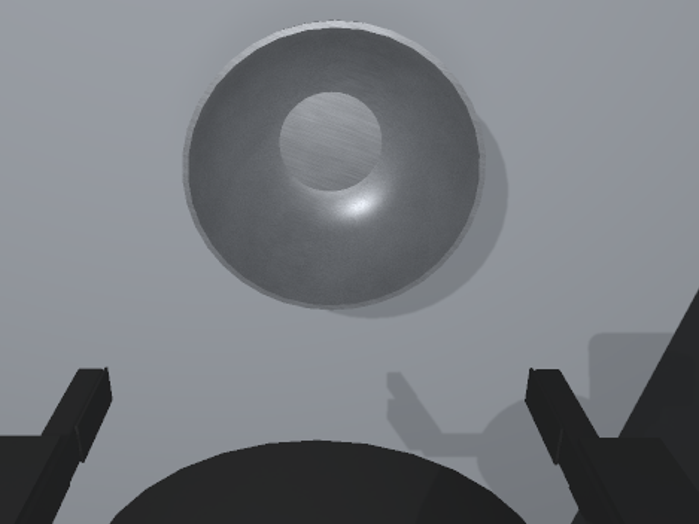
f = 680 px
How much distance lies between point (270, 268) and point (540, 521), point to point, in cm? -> Roughly 32.2 cm.
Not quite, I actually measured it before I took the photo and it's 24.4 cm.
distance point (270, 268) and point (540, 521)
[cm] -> 24.4 cm
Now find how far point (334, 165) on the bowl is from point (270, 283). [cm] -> It comes to 6.3 cm.
